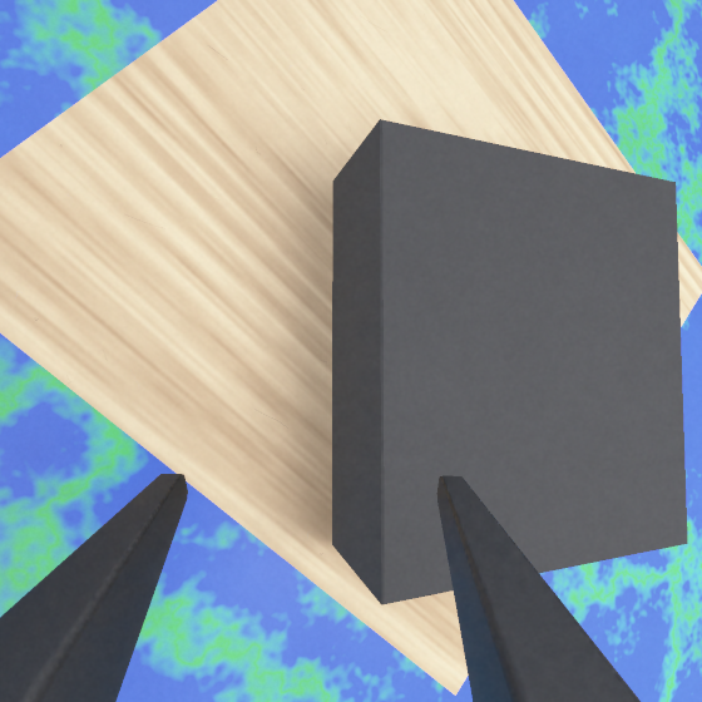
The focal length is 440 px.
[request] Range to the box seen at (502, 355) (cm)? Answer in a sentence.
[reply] The range from the camera to the box seen at (502, 355) is 18.4 cm.
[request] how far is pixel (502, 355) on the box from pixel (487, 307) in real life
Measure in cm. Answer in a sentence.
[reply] Pixel (502, 355) on the box and pixel (487, 307) are 2.1 cm apart.
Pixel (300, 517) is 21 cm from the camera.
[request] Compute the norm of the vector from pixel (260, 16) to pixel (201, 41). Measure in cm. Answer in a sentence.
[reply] The 3D distance between pixel (260, 16) and pixel (201, 41) comes to 3.3 cm.
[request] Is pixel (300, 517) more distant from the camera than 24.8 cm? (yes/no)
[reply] no
